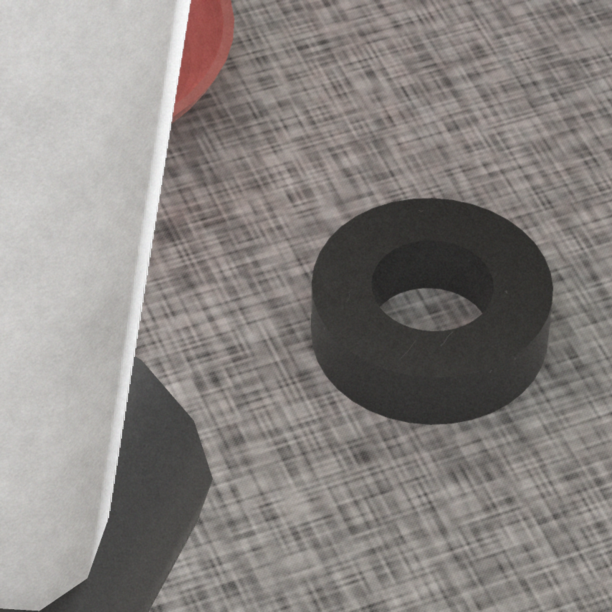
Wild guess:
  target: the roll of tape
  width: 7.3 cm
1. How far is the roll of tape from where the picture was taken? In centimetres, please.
69.2
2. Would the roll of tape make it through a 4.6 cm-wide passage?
no
